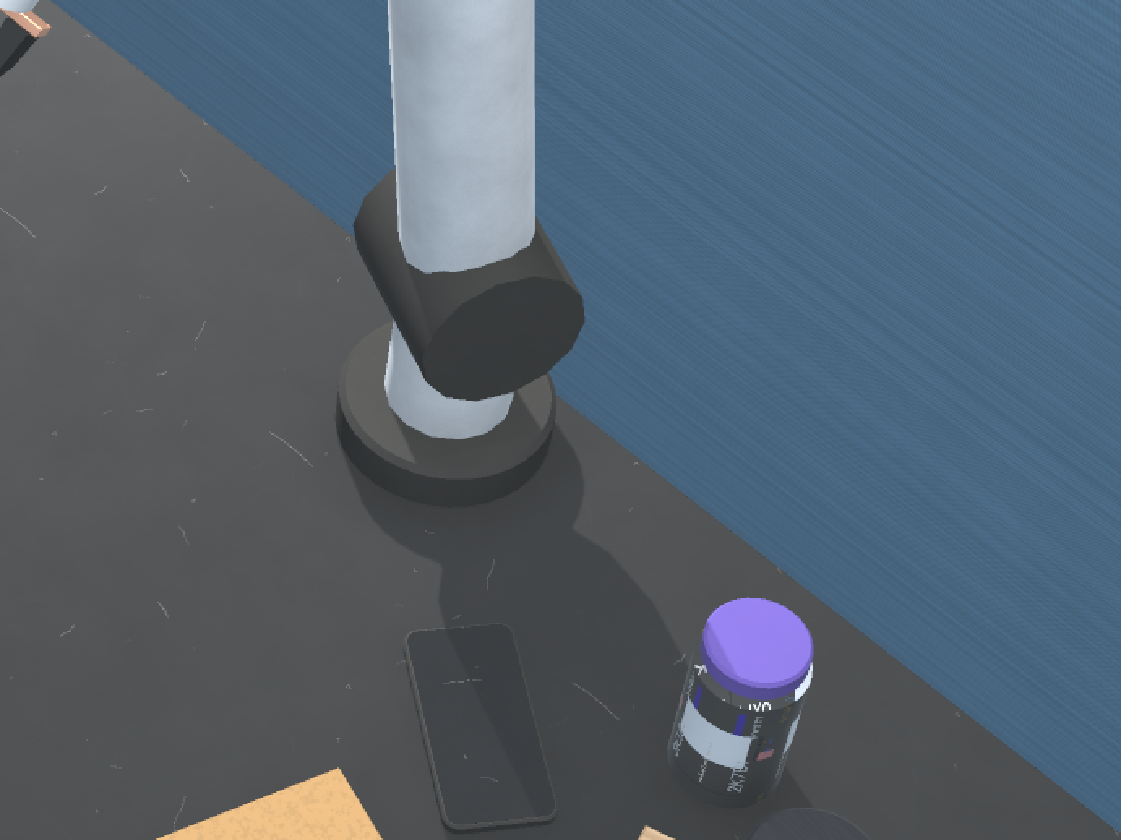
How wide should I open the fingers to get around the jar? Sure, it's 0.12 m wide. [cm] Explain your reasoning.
Real size = 12.0 cm (from the question)
There's nothing to calculate: the width is 12.0 cm.
